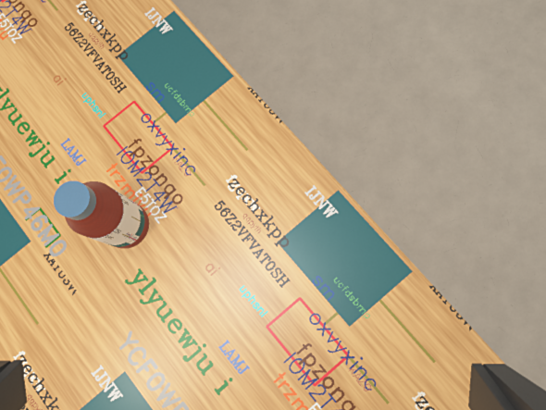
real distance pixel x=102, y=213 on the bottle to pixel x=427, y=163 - 105.7 centimetres
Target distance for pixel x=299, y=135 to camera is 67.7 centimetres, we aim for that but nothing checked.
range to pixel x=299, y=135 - 137.6 centimetres
